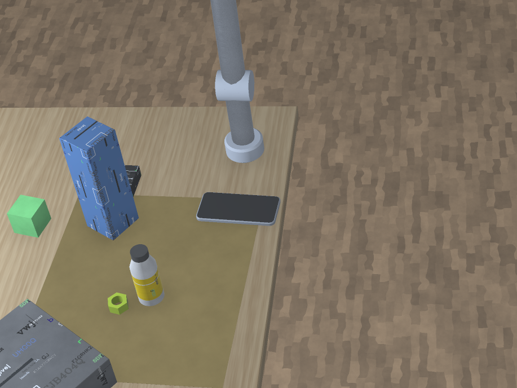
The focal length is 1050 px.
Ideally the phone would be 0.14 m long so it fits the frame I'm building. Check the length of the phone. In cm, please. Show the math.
Distance from the camera ~ 195.5 cm
Edge pixels: (199, 206), (277, 211)
Apparent size = sqrt((277 - 199)**2 + (211 - 206)**2) = 78 px
Physical size = distance from the camera * apparent size / focal length = 195.5 * 78 / 1050 = 14.5 cm
